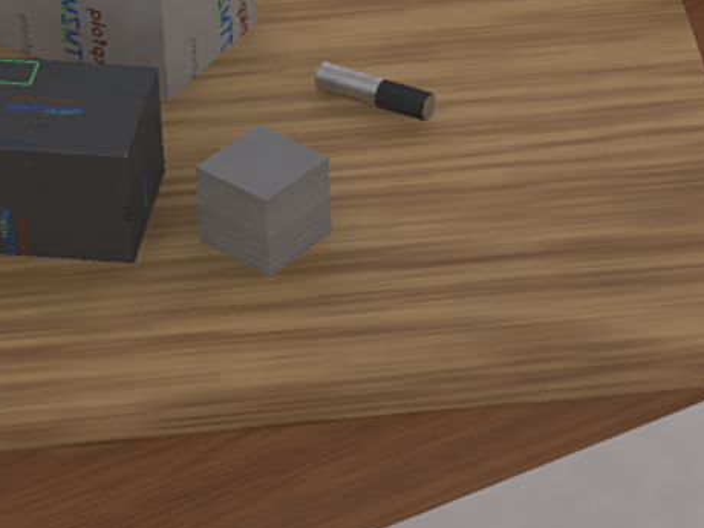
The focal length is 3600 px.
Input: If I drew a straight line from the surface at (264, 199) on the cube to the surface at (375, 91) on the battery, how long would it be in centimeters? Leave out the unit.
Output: 10.6
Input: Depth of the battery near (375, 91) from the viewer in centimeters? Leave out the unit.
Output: 128.5
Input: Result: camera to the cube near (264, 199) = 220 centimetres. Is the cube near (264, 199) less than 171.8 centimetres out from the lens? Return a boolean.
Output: false
